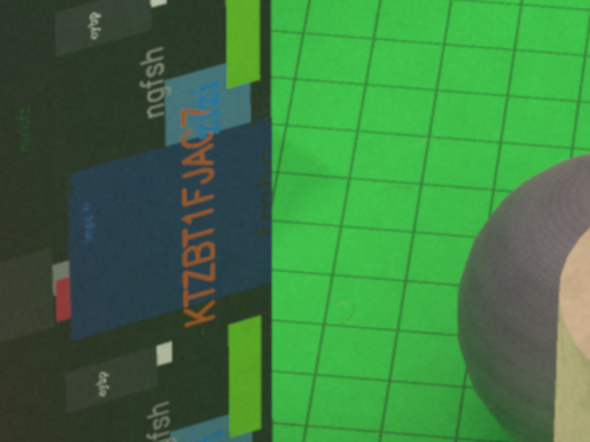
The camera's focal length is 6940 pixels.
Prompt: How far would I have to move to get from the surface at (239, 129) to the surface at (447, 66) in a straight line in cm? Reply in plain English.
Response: Going straight from the surface at (239, 129) to the surface at (447, 66) covers 20.6cm.

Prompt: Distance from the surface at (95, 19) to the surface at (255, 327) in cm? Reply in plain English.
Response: The surface at (255, 327) and the surface at (95, 19) are 5.6cm apart.

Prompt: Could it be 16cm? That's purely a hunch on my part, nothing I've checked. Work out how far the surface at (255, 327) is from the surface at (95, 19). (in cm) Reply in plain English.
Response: In the real scene, the surface at (255, 327) and the surface at (95, 19) are separated by 5.6cm, point to point.

